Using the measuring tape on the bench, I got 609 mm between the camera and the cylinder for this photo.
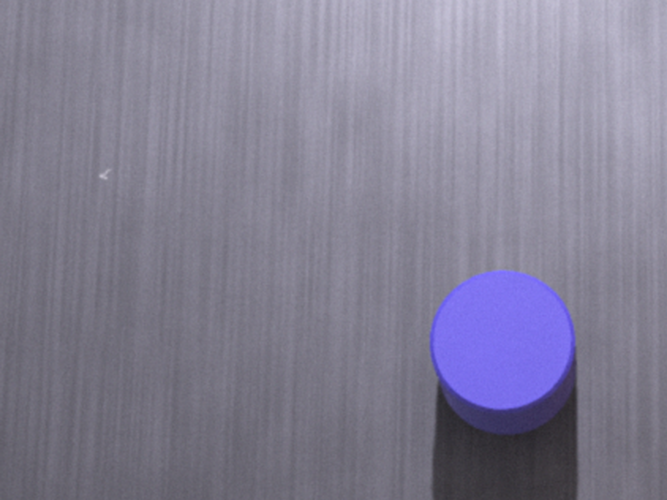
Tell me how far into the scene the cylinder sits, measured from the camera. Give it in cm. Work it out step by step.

Distance ≈ 60.9 cm (as stated)
There's nothing to calculate: the depth is 60.9 cm.
